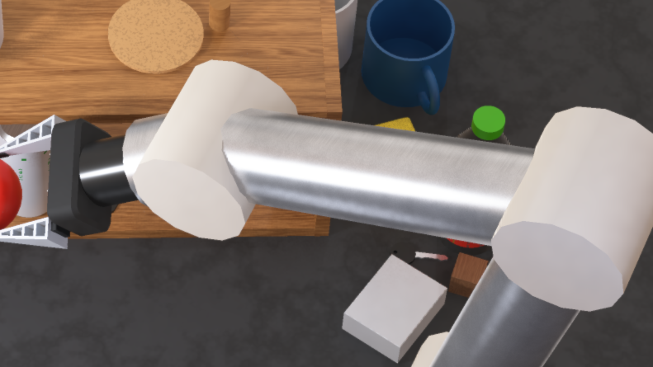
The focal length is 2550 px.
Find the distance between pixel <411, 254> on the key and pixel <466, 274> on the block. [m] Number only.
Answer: 0.07
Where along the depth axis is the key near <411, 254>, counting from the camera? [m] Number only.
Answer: 2.51
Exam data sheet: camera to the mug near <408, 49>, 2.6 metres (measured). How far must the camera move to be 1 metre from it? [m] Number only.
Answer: 1.6
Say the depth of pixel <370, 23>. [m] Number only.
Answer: 2.54
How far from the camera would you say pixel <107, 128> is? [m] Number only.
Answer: 2.51
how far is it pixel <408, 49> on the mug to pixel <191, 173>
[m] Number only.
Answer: 0.57
